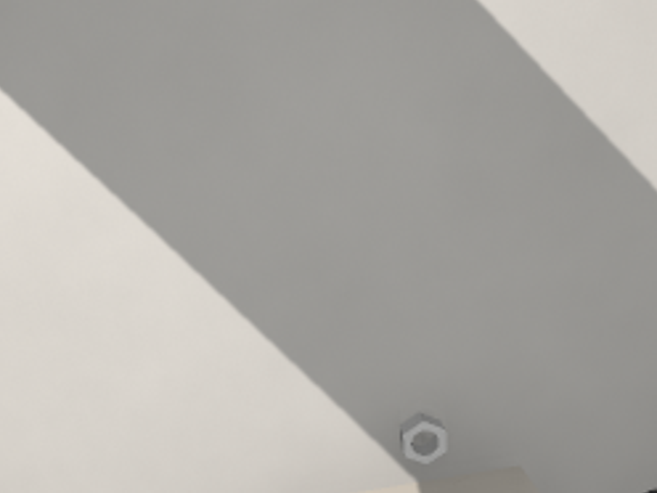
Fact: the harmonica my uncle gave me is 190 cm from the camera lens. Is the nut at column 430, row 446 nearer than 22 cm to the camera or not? yes
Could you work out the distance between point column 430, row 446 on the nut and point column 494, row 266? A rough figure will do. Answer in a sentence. The direct distance between point column 430, row 446 on the nut and point column 494, row 266 works out to 6 cm.
